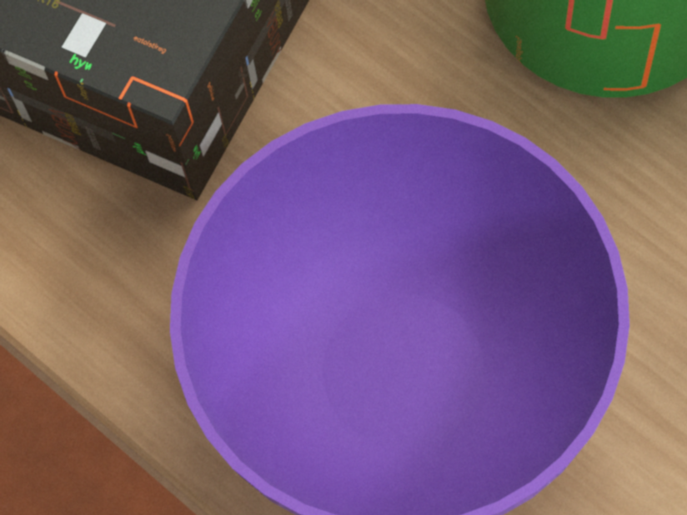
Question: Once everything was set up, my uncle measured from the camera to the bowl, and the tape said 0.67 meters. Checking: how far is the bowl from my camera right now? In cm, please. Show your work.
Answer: Depth = 67.0 cm (from the question)
Answer: 67.0 cm
